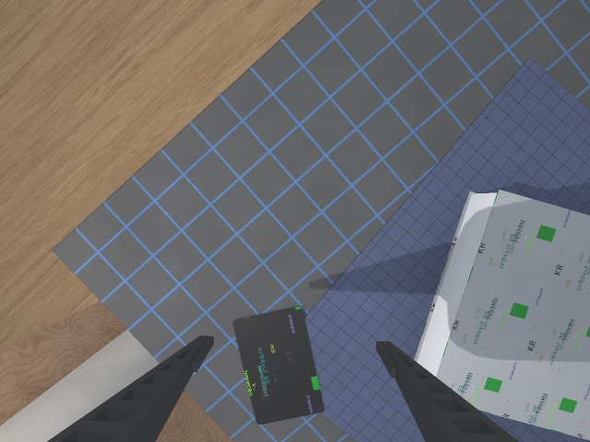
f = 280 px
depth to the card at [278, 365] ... 21.4 cm
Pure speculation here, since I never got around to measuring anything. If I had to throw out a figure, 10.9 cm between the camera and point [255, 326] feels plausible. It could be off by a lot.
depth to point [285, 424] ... 22.1 cm
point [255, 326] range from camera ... 21.2 cm
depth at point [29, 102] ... 85.7 cm
